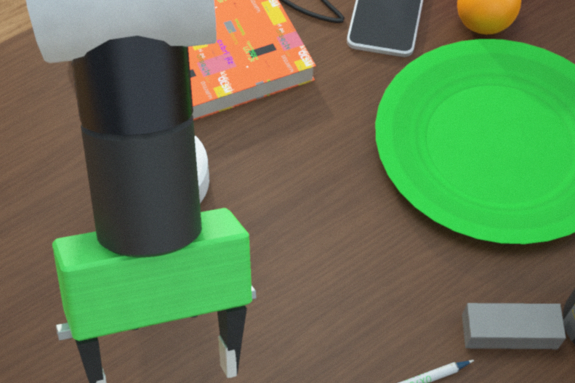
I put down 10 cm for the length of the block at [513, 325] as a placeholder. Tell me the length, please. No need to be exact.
9 cm
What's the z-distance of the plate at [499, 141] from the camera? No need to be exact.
87 cm
